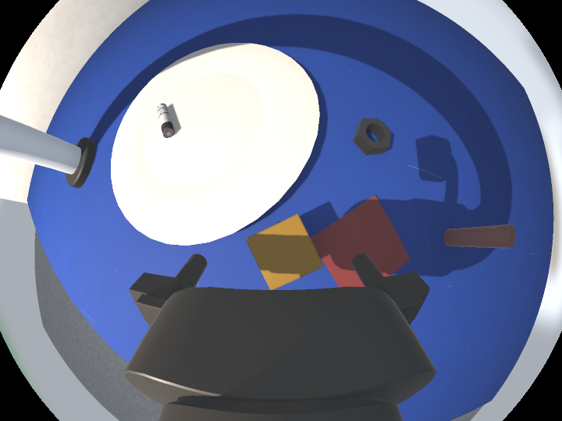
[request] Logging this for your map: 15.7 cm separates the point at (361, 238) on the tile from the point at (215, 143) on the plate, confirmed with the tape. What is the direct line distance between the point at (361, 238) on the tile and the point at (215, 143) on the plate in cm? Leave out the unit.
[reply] 15.7
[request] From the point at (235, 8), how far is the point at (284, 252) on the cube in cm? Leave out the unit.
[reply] 43.6
